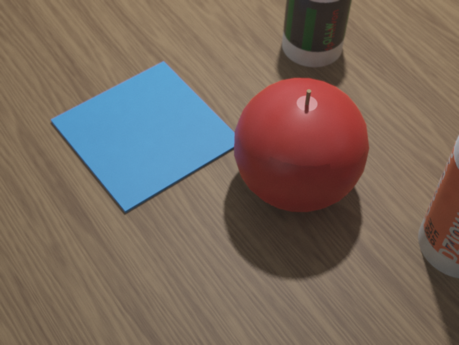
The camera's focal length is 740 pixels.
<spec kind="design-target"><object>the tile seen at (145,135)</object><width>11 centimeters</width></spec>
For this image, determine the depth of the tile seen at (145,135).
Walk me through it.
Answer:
Actual size: about 9.3 cm
Edge pixels: (87, 166), (201, 99)
Size in the image = sqrt((201 - 87)^2 + (166 - 99)^2) = 132 px
Distance from the camera = focal length * actual size / size in the image = 740 * 9.3 / 132 = 52.1 cm
